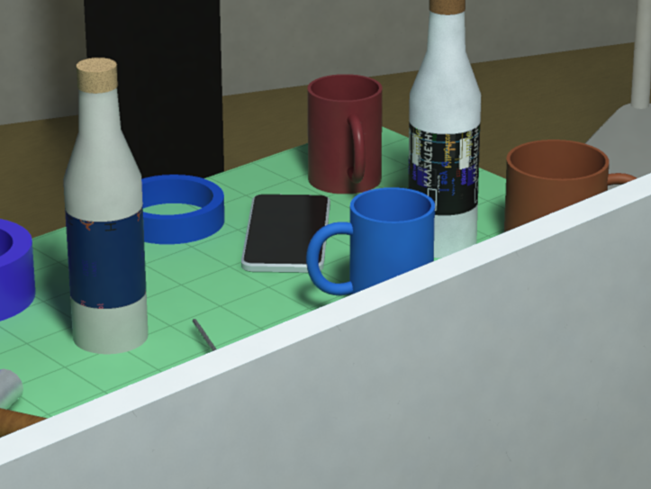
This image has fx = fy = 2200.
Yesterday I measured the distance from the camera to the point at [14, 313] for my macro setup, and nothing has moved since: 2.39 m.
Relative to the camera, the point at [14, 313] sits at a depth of 2.39 m.
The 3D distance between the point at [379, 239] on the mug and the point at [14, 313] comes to 0.41 m.
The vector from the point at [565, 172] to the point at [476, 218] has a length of 0.12 m.
